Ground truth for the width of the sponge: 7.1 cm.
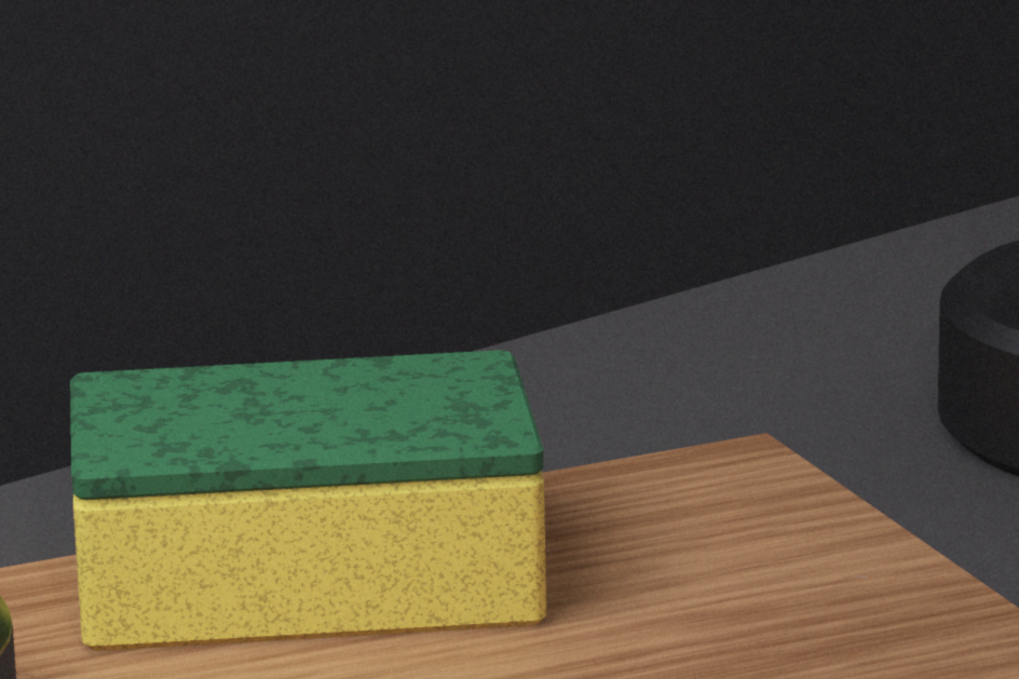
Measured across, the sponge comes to 7.1 cm.
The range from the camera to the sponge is 62.3 cm.
